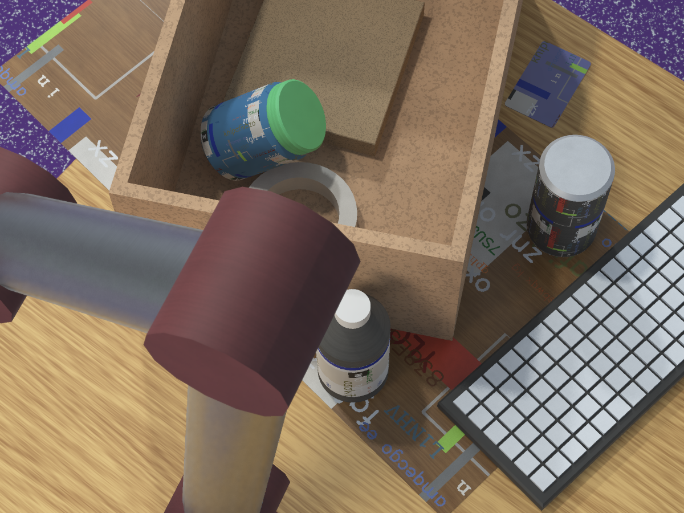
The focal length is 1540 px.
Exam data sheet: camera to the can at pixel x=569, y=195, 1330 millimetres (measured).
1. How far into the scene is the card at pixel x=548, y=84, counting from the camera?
1518 millimetres.
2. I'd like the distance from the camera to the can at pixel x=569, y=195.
1330 millimetres.
